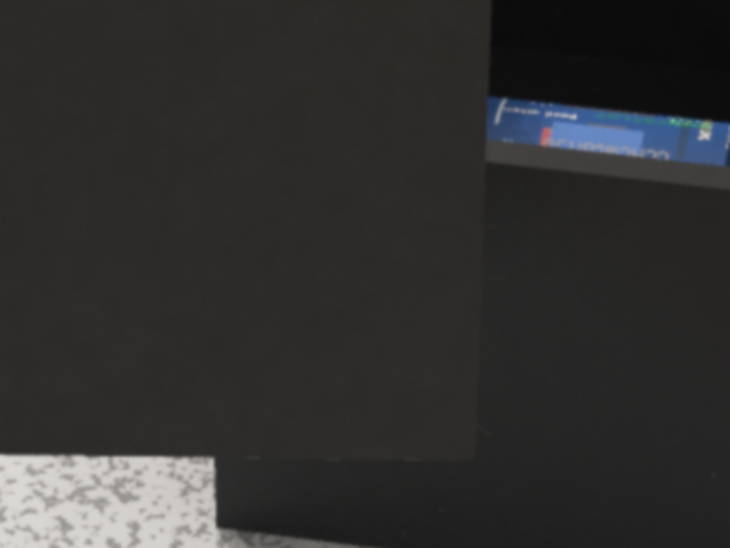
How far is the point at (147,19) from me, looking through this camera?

976 millimetres

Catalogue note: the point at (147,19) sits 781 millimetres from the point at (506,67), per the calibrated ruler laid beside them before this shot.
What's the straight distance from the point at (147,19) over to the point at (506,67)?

781 millimetres

